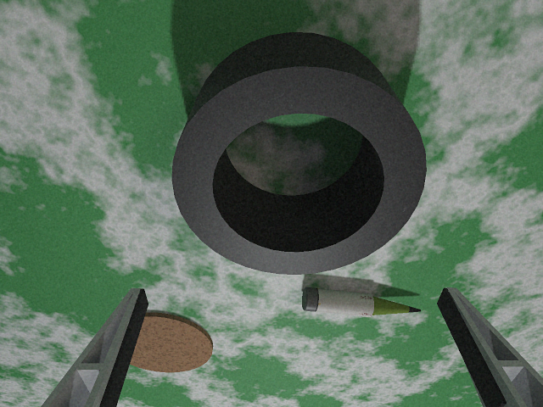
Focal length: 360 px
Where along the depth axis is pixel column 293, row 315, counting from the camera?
301mm

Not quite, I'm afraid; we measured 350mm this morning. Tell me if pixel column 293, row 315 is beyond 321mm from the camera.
yes

